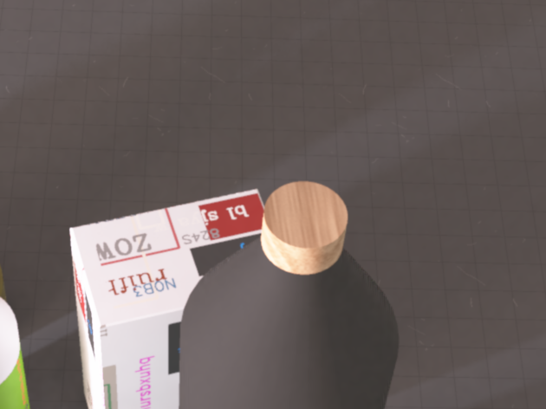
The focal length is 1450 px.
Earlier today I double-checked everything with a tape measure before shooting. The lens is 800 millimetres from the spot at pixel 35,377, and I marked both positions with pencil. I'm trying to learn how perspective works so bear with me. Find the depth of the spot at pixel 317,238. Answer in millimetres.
It's 495 millimetres away.
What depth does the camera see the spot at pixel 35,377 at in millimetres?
No need to estimate: it's 800 millimetres.
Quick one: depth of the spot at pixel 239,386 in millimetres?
It's 533 millimetres away.
